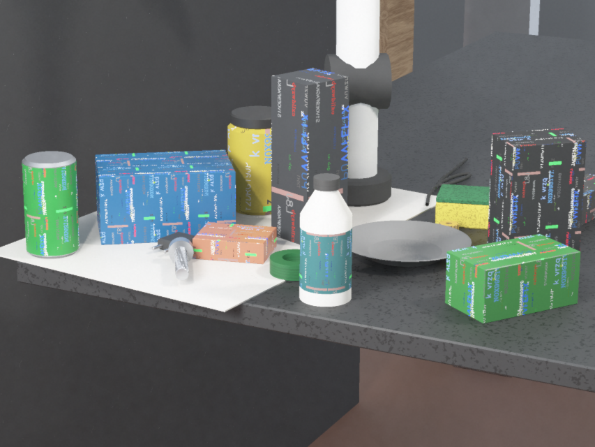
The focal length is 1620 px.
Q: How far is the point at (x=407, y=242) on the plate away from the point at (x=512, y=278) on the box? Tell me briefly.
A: It comes to 28 cm.
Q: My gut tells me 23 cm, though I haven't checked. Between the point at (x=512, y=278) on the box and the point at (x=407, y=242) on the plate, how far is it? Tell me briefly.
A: Close to 28 cm.
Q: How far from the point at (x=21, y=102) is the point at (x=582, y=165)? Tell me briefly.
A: Estimated: 94 cm.
